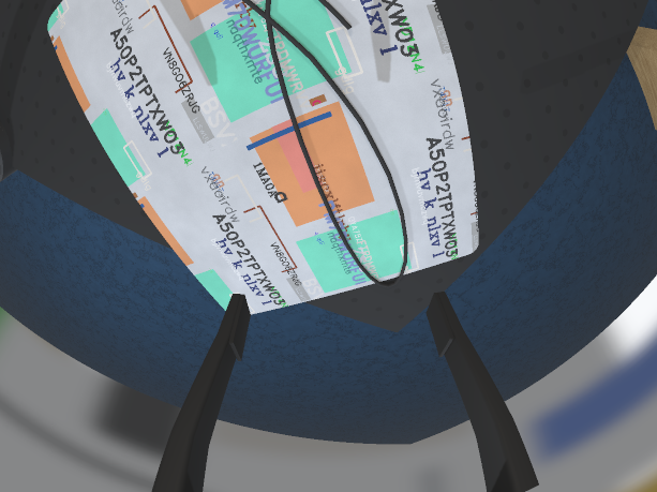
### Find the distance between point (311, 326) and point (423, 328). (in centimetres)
82.7 centimetres

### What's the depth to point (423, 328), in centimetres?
191.2 centimetres

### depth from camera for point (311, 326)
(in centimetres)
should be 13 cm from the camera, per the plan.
186 centimetres

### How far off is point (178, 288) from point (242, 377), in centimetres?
127.6 centimetres

